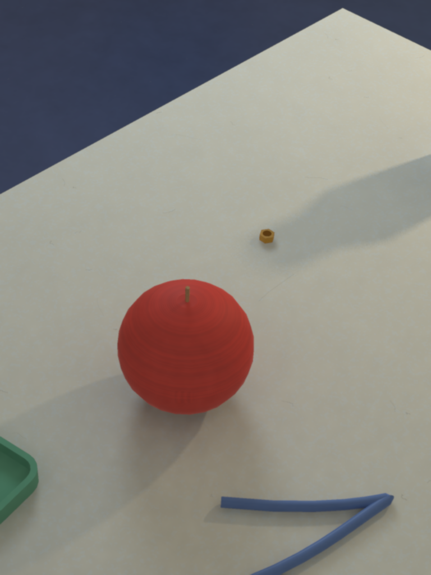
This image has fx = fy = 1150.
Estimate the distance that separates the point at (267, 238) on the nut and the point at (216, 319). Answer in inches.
Roughly 6.6 in.
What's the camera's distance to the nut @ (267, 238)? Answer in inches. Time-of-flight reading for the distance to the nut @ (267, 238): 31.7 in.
31.7 in.
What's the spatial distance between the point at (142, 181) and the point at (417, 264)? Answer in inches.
Roughly 8.4 in.
